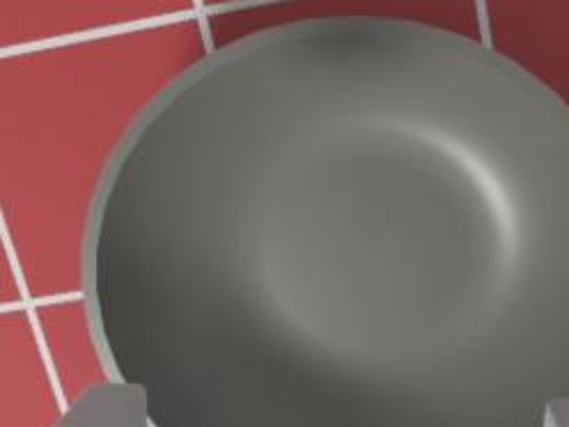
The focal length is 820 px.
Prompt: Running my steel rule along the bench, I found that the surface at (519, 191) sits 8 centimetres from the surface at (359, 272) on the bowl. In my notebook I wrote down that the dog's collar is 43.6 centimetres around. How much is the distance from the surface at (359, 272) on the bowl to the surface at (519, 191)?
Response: 8 centimetres

